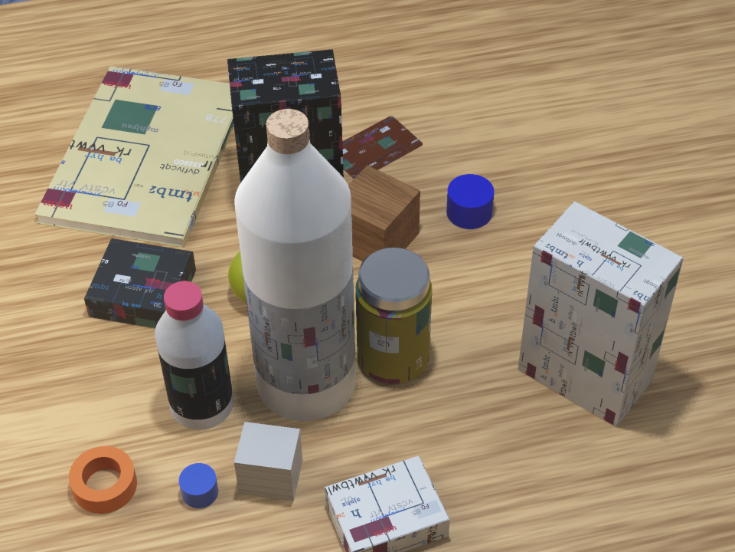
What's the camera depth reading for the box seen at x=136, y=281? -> Roughly 1.253 meters.
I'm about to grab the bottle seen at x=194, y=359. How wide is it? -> Roughly 0.054 meters.
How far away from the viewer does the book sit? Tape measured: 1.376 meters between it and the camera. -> 1.376 meters.
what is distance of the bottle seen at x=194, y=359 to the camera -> Roughly 1.106 meters.
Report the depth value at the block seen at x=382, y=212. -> Roughly 1.262 meters.
